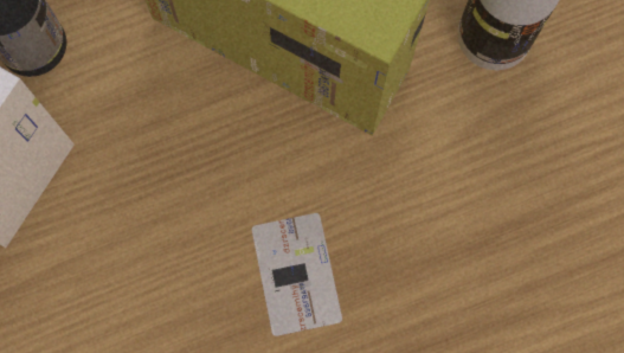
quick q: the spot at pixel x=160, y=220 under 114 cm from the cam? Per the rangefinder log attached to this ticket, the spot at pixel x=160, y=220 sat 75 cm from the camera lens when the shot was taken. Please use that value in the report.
yes
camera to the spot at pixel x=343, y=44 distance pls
62 cm
